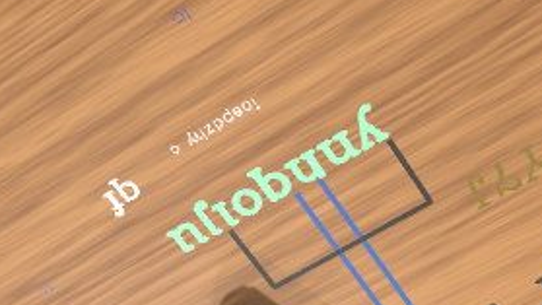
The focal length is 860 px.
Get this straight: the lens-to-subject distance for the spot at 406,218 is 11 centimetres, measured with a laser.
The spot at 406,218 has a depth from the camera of 11 centimetres.
